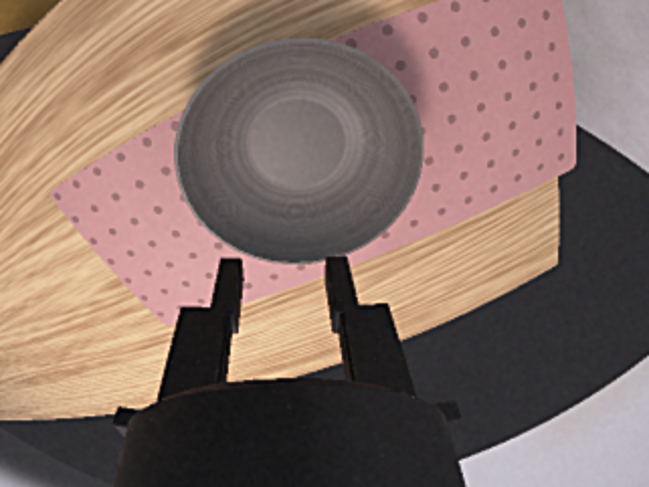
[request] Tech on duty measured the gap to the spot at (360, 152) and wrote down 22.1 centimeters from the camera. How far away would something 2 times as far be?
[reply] 44.2 centimeters
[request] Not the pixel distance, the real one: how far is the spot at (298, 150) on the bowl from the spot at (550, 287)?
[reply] 137.2 centimeters
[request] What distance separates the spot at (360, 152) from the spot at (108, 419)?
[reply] 207.5 centimeters
